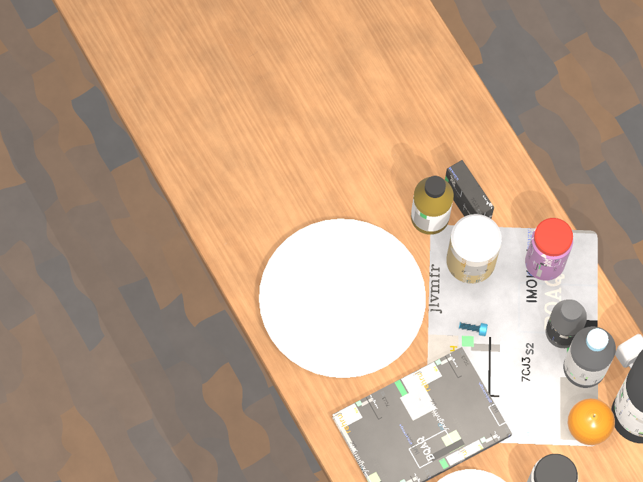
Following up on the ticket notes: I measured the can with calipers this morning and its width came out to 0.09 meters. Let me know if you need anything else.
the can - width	0.09 meters
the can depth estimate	3.97 meters
